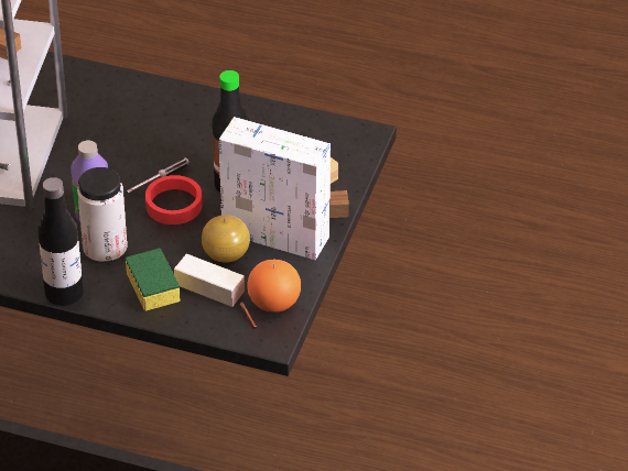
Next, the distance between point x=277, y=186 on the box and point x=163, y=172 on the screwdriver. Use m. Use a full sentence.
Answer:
The straight-line distance between point x=277, y=186 on the box and point x=163, y=172 on the screwdriver is 0.28 metres.
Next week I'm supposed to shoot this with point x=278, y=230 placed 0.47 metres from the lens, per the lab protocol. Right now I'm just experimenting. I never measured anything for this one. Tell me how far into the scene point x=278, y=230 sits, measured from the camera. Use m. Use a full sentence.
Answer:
Relative to the camera, point x=278, y=230 sits at a depth of 3.58 metres.
